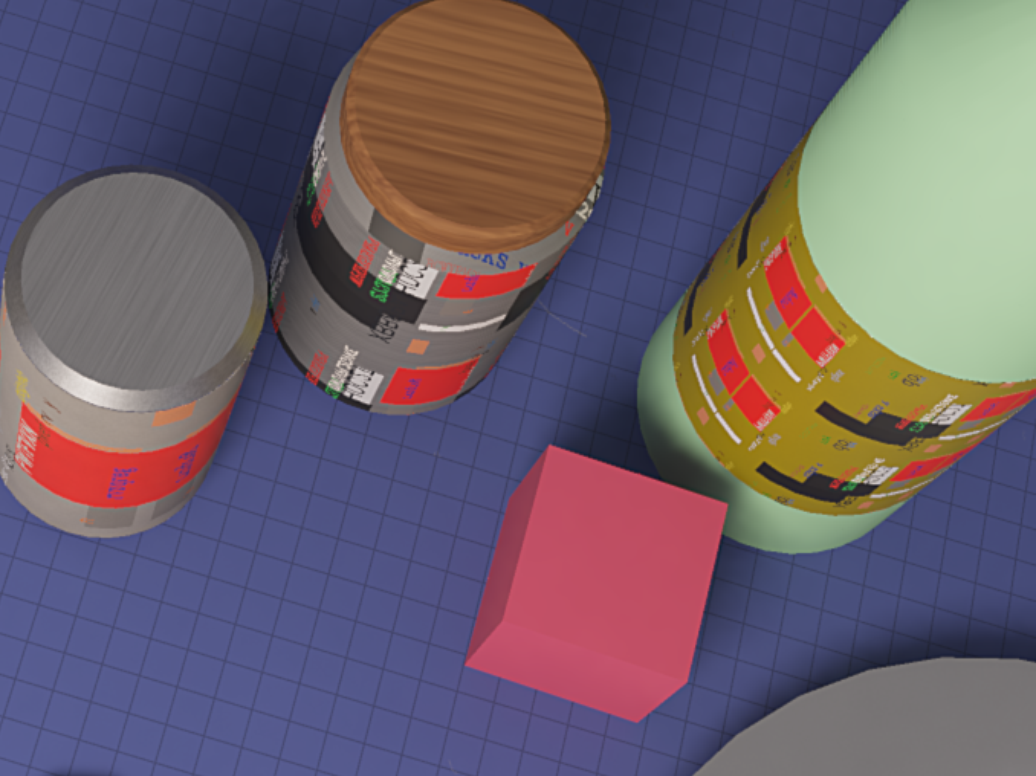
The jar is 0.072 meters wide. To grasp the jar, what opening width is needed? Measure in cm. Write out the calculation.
True size ≈ 7.2 cm (as stated)
So the width is 7.2 cm.
